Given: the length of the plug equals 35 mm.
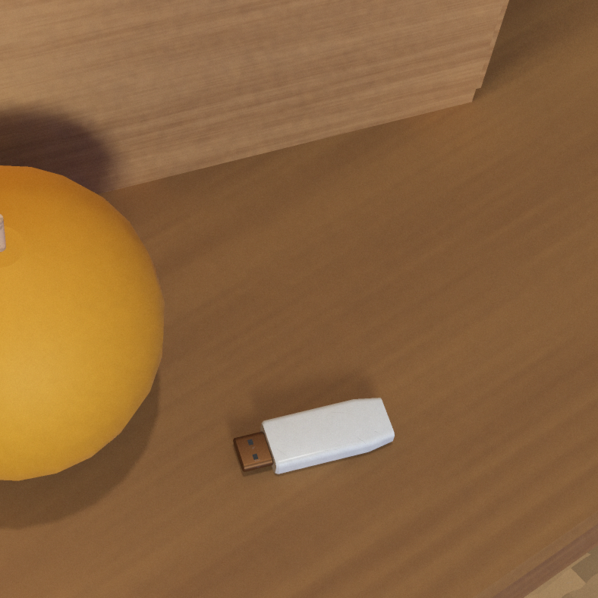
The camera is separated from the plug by 366 mm.
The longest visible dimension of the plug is 35 mm.
